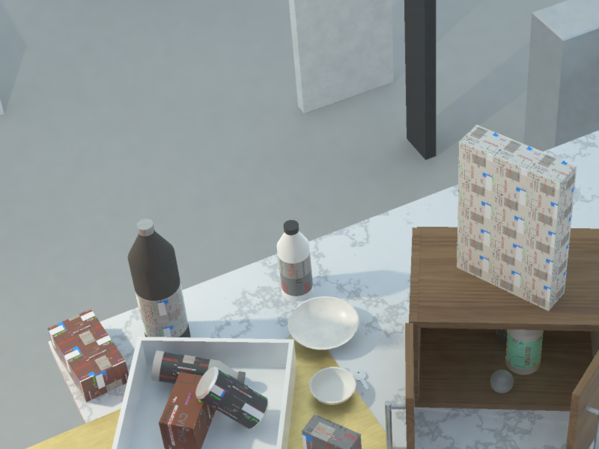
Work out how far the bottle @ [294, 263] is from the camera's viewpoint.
2.6 meters
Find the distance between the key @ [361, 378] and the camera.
2.5 meters
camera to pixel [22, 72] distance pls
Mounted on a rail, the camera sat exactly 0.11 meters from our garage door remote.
4.8 meters
